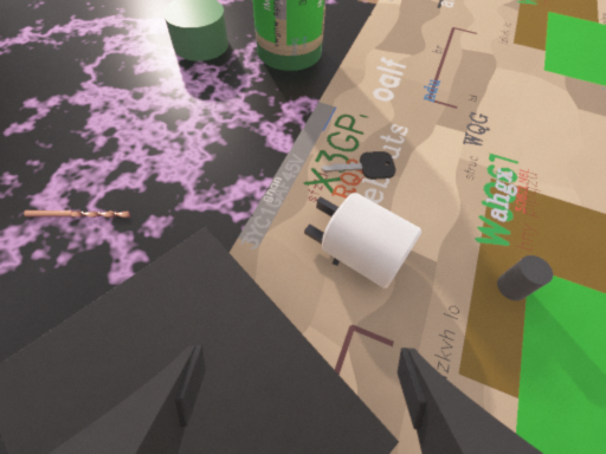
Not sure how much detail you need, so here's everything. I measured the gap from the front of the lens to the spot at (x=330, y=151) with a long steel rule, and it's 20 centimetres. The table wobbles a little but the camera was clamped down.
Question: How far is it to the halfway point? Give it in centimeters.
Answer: 10 centimeters.

